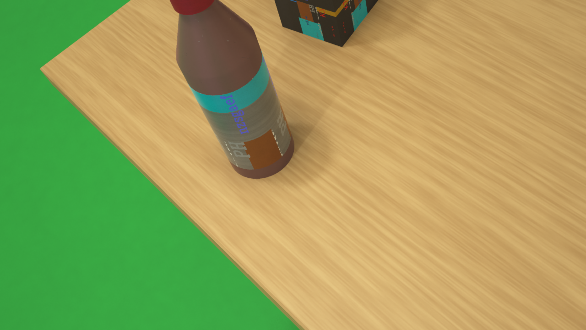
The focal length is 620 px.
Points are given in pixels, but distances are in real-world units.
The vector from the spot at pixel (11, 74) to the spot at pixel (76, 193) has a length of 63 centimetres.
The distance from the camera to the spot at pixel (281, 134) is 50.9 centimetres.
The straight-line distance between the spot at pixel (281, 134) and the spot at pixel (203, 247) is 114.2 centimetres.
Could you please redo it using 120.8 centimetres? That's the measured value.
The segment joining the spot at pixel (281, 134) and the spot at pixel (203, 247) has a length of 120.8 centimetres.
